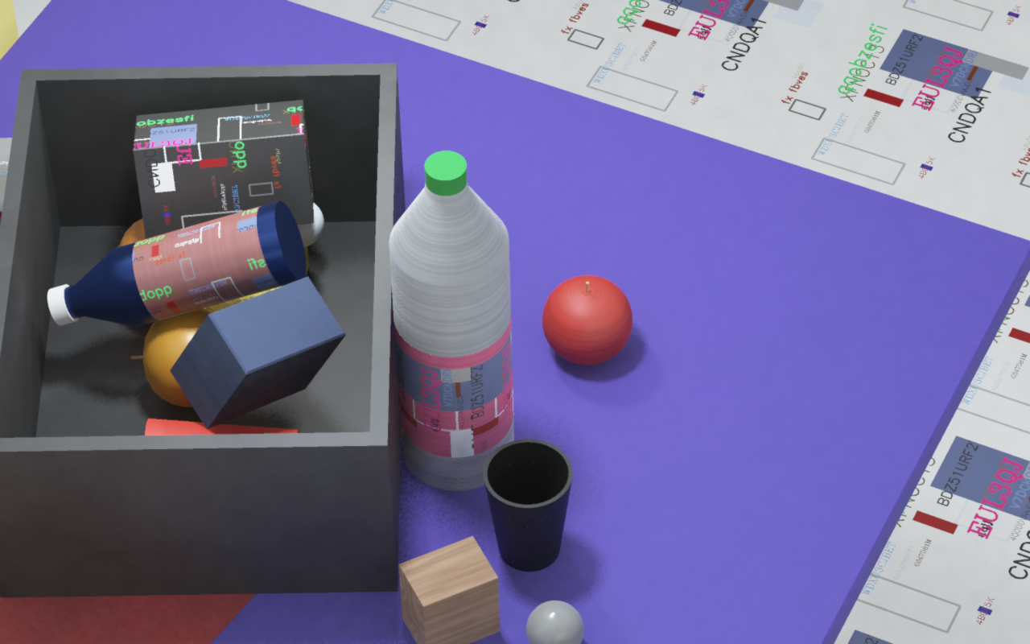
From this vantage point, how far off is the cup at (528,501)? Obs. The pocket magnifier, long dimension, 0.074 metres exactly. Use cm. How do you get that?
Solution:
Real span ≈ 10.0 cm
Opposite edges: (512, 566), (533, 439)
Span in pixels = sqrt((533 - 512)^2 + (566 - 439)^2) = 129 px
Focal length ≈ 3340 px
Depth = focal length * real span / span in pixels = 3340 * 10.0 / 129 = 258.9 cm
